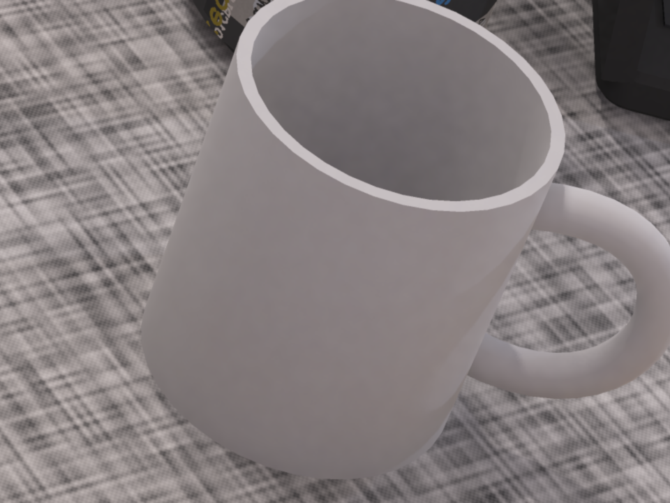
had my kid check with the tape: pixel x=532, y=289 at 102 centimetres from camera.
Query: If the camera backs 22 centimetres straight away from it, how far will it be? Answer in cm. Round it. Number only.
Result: 124
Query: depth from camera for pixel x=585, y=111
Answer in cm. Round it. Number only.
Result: 110
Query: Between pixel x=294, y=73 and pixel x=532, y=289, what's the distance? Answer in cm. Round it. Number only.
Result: 12
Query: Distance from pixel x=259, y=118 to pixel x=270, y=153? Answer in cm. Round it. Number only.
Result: 1
